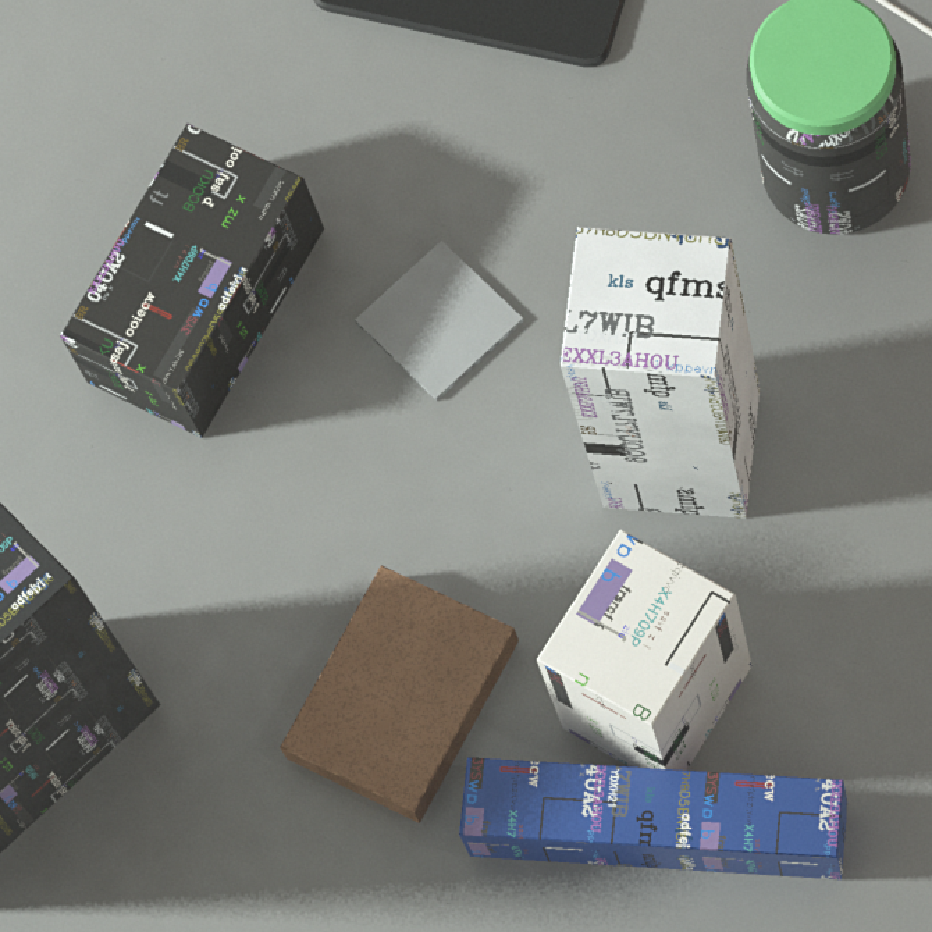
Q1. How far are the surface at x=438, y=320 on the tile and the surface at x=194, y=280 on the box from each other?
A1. Straight line: 13 centimetres.

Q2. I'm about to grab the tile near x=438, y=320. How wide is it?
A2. 6 centimetres or so.

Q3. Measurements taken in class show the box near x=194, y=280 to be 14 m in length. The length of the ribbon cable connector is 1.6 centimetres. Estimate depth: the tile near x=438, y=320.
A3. Estimated at 237 centimetres.

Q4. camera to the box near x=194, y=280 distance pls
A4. Estimated at 231 centimetres.

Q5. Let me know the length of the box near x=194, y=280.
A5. About 14 centimetres, going by the photo. Is 14 m a typo?

